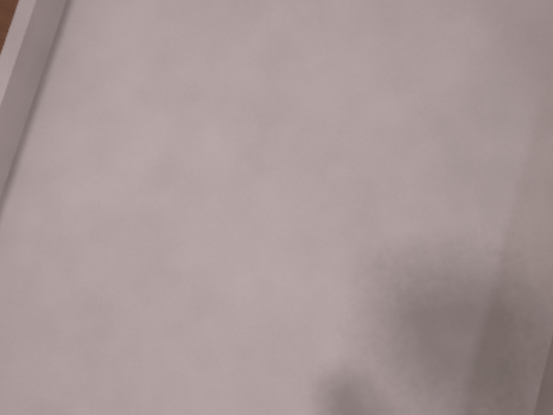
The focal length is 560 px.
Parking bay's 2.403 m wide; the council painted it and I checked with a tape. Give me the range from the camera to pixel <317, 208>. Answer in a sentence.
That's 0.216 m.

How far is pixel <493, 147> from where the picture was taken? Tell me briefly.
Estimated at 0.214 m.

